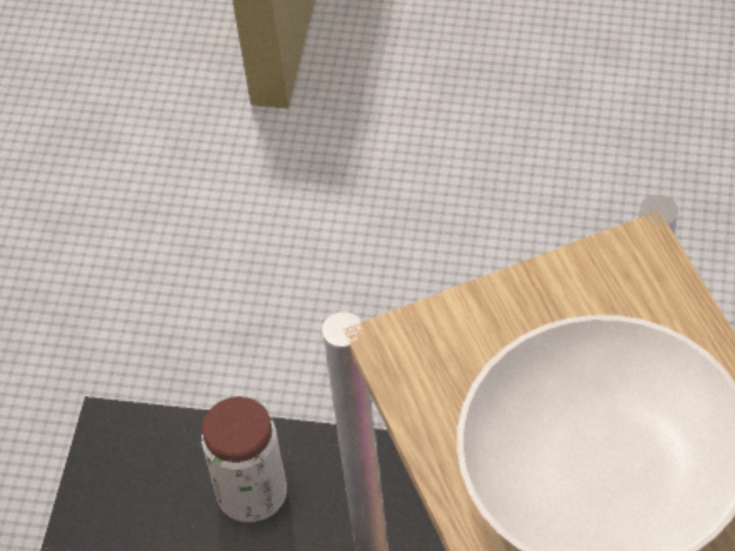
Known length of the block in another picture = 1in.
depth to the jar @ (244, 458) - 63.2in.
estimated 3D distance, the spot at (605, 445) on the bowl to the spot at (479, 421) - 2.7in.
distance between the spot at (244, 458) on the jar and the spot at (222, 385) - 41.9in.
